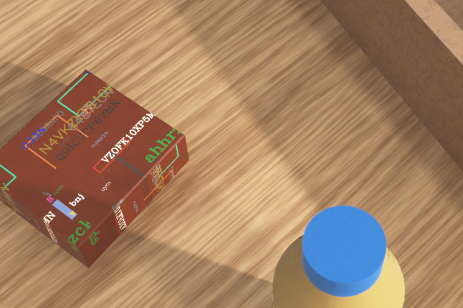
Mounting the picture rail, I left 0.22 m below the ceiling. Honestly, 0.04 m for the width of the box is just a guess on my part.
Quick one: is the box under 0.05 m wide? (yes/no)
No.

